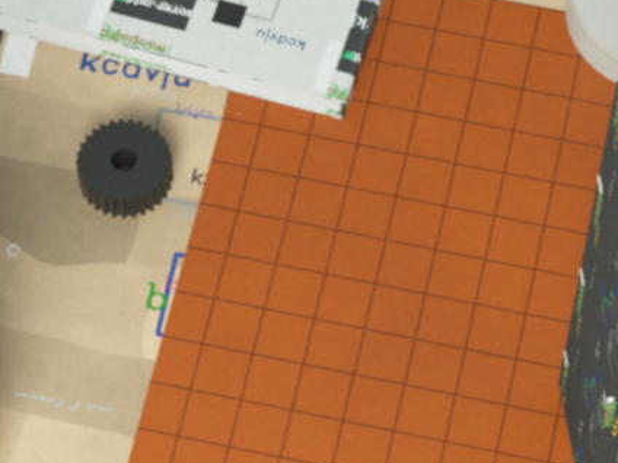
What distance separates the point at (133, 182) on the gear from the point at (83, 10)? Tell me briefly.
I get 70 millimetres.
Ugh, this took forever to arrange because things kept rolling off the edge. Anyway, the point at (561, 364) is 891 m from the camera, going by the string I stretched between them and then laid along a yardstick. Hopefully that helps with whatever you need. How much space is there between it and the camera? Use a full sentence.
About 891 millimetres, going by the photo. Is 891 m a typo?
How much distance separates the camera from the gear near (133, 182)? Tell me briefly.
Close to 925 millimetres.
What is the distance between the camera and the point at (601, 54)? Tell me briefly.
The depth is 949 millimetres.
